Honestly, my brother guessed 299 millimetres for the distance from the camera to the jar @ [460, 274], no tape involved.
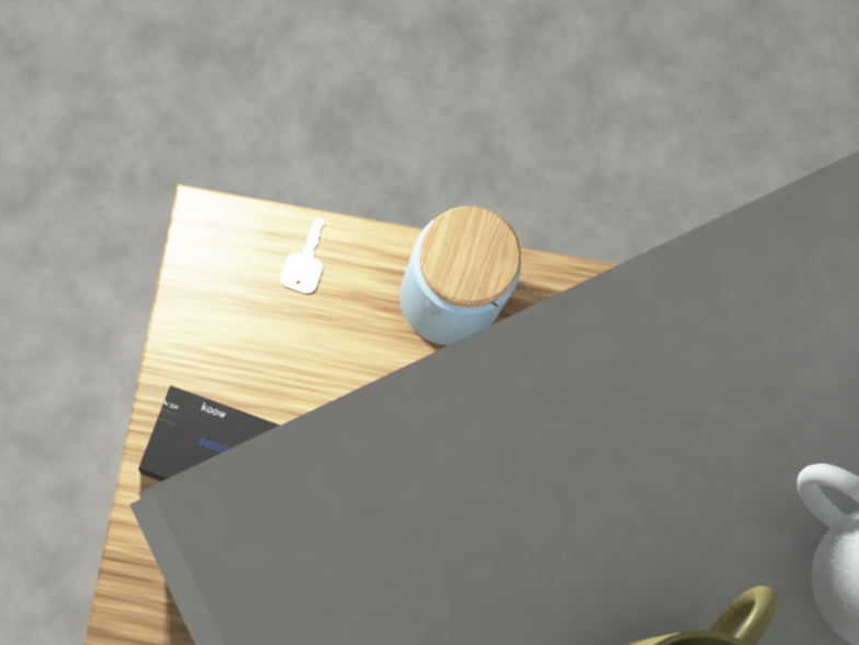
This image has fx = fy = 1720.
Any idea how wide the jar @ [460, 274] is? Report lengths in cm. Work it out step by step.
Depth ~ 120.1 cm
Edges: (413, 252), (507, 299)
Span in pixels = sqrt((507 - 413)**2 + (299 - 252)**2) = 105 px
Real span = depth * span in pixels / focal length = 120.1 * 105 / 1720 = 7.3 cm
